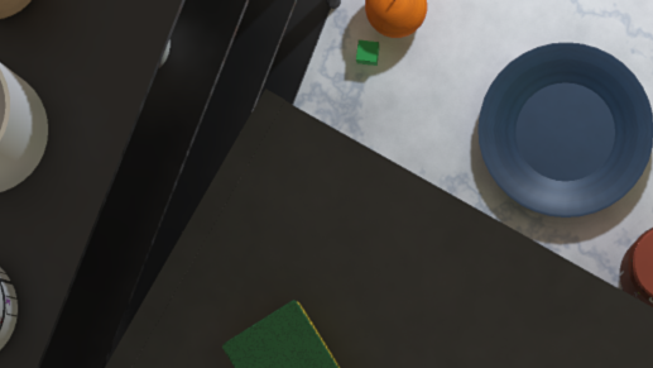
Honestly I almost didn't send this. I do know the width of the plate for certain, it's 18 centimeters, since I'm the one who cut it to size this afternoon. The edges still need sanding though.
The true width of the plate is 18 centimeters.
